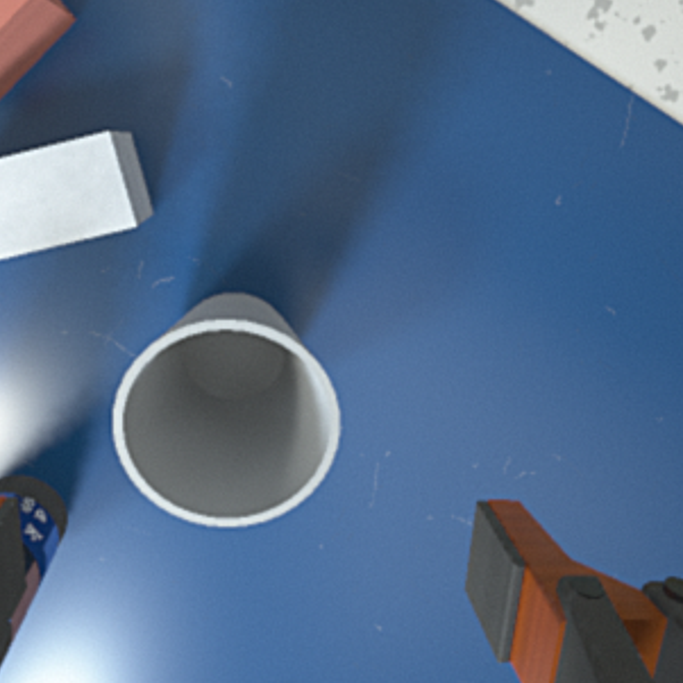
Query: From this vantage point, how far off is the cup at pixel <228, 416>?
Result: 26 cm.
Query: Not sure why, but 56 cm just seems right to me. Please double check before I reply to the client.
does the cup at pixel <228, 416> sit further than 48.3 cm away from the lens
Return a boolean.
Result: False
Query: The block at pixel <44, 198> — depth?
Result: 20.1 cm.
